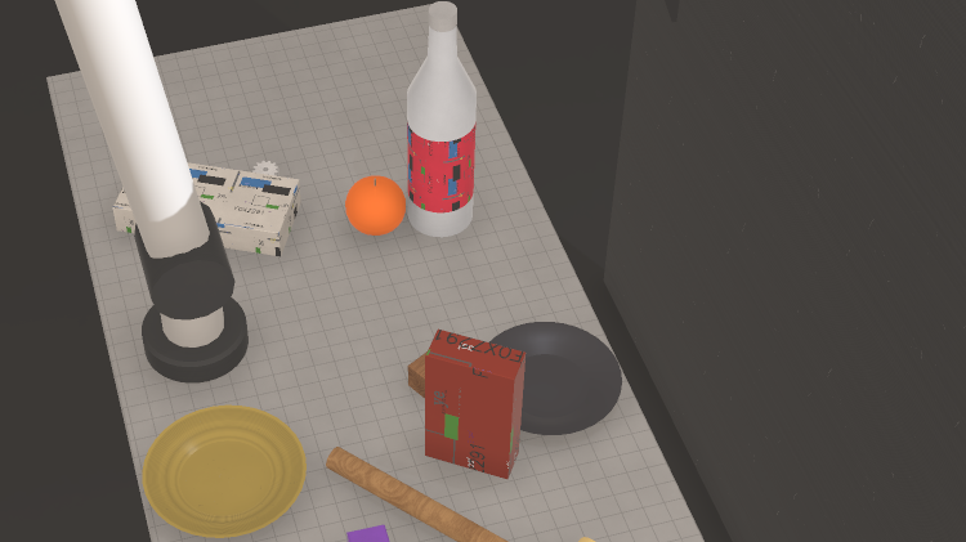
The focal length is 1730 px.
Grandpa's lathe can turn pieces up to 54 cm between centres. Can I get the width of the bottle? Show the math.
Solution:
Depth ≈ 189.0 cm
Edges: (407, 119), (474, 119)
Apparent span = 474 - 407 = 67 px
True span = depth · apparent span / focal length = 189.0 · 67 / 1730 = 7.3 cm
